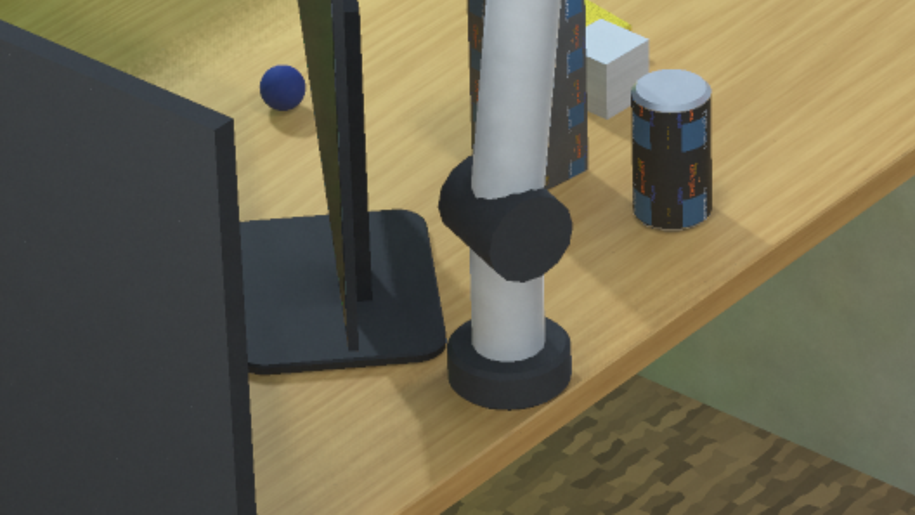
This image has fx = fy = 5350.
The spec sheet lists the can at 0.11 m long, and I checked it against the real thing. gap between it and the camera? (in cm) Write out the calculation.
Physical size ≈ 11.0 cm (given)
Edge pixels: (671, 70), (671, 231)
Apparent size = 231 - 70 = 161 px
Distance from the camera = focal length · physical size / apparent size = 5350 · 11.0 / 161 = 365.5 cm
